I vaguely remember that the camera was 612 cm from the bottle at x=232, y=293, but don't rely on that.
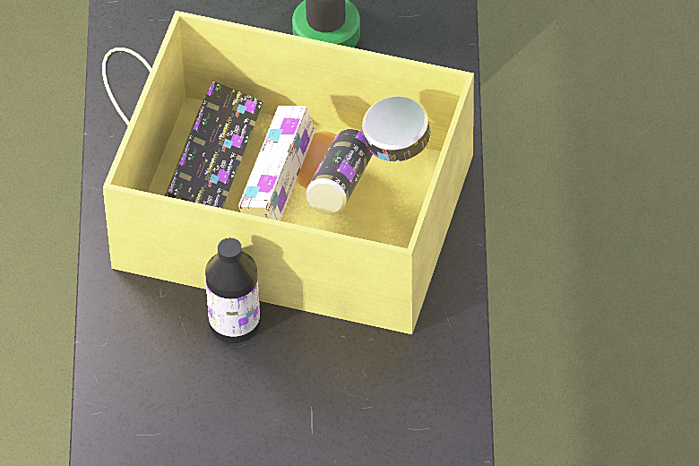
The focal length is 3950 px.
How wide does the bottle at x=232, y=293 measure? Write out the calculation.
Depth ≈ 493.4 cm
Endpoints: (207, 291), (257, 288)
Apparent size = √((257 - 207)² + (291 - 288)²) = 50 px
True size = depth · apparent size / focal length = 493.4 · 50 / 3950 = 6.2 cm
